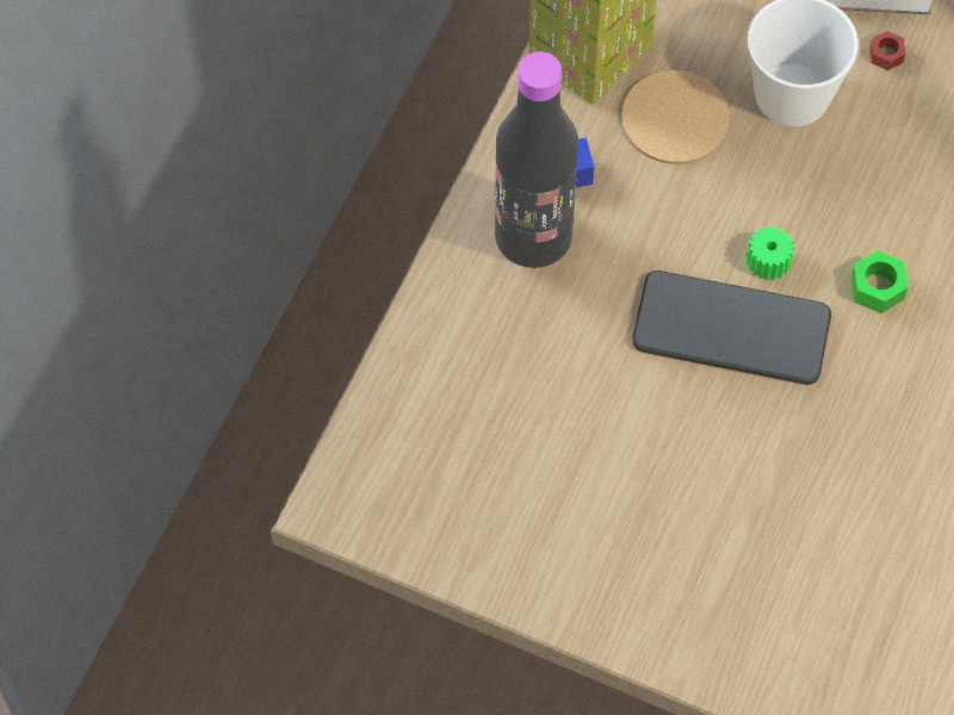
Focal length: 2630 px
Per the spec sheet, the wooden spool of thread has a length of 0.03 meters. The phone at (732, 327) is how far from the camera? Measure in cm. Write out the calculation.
Physical size ≈ 14.2 cm
Endpoints: (639, 309), (824, 345)
Size in the image = sqrt((824 - 639)^2 + (345 - 309)^2) = 188 px
Depth = focal length * physical size / size in the image = 2630 * 14.2 / 188 = 198.6 cm
